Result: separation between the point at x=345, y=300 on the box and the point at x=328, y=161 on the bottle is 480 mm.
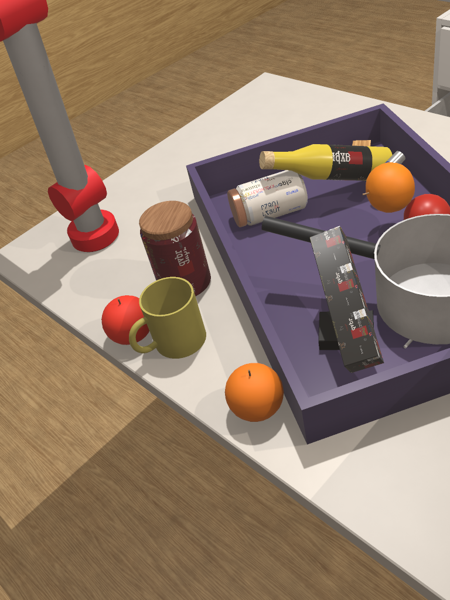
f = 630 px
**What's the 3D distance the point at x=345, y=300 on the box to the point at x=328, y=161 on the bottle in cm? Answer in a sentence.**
Going straight from the point at x=345, y=300 on the box to the point at x=328, y=161 on the bottle covers 48 centimetres.

